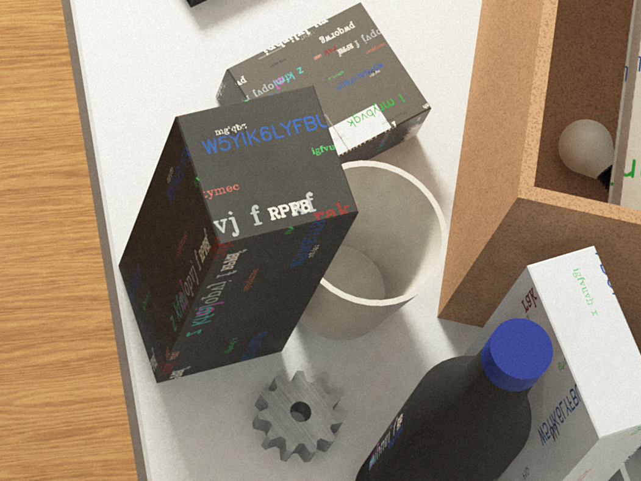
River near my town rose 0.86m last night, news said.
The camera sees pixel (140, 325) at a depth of 1.63m.
